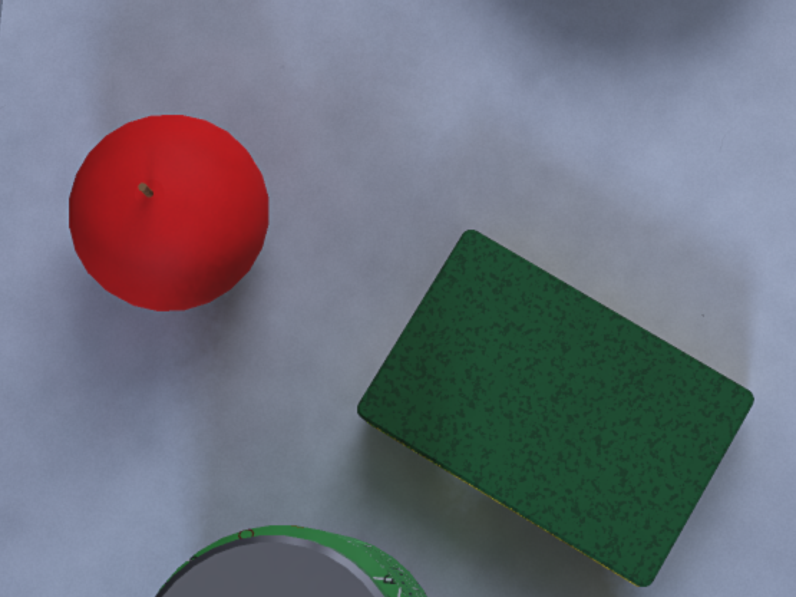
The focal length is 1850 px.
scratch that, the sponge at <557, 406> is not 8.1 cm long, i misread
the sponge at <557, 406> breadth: 7.1 cm
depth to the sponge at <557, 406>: 59.8 cm
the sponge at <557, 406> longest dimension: 10.9 cm
